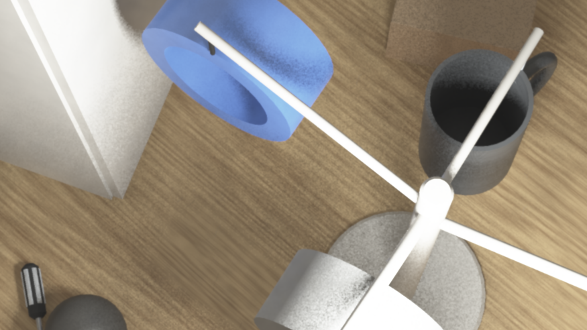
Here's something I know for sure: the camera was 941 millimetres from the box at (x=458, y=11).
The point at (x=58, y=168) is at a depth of 932 millimetres.
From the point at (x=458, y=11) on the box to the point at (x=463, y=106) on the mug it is 105 millimetres.
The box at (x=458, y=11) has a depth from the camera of 941 millimetres.
